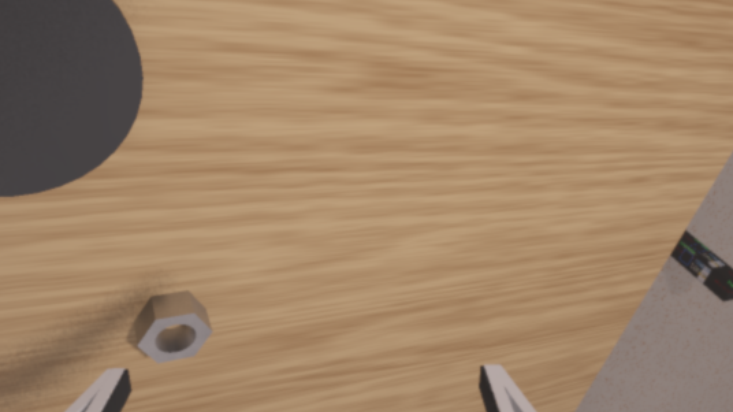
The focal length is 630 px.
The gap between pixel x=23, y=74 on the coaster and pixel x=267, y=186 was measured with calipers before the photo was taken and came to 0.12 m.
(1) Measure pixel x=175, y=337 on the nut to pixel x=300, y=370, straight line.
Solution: 0.102 m.
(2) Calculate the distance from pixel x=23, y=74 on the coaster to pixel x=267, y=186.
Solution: 0.12 m.
